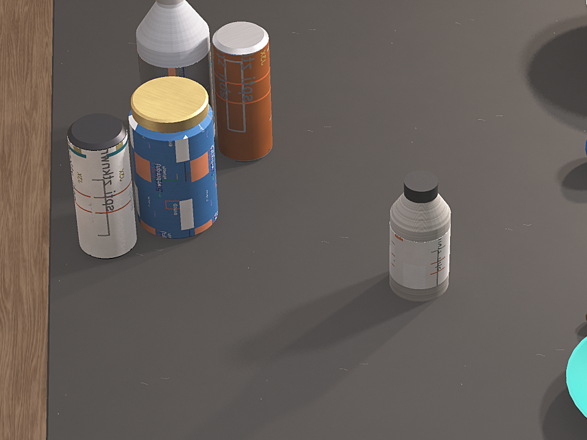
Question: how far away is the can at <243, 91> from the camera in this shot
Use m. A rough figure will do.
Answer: The depth is 2 m.

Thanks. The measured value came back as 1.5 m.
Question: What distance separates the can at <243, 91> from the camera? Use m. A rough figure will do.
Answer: From what you told me, 1.5 m.

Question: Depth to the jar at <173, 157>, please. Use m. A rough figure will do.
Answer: It's 1.4 m away.

